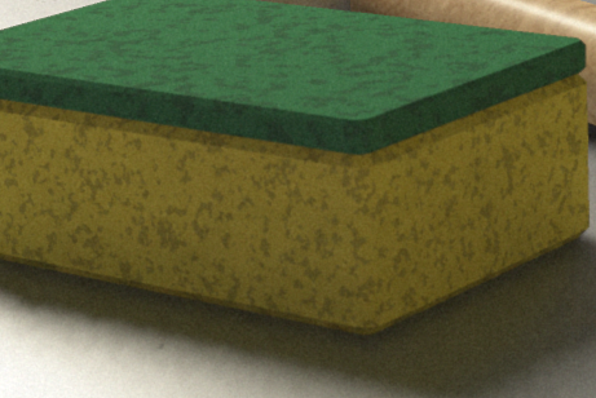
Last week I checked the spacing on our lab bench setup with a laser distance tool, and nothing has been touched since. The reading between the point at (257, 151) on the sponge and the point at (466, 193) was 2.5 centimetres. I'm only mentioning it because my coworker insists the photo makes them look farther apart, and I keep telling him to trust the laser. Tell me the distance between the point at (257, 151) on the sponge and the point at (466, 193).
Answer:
Based on your figure, 2.5 centimetres.
